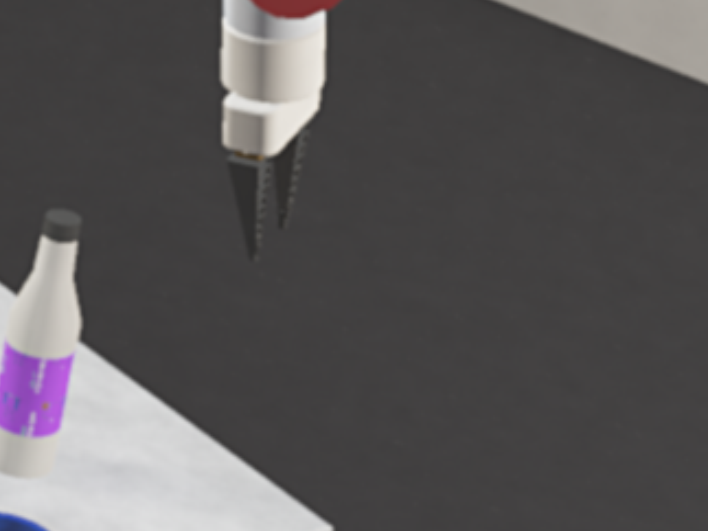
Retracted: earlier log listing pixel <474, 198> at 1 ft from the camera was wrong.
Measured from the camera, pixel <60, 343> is 10 ft away.
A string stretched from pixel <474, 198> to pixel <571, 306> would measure 1 ft.
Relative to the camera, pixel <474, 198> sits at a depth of 18 ft.
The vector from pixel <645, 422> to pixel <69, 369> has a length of 6 ft.
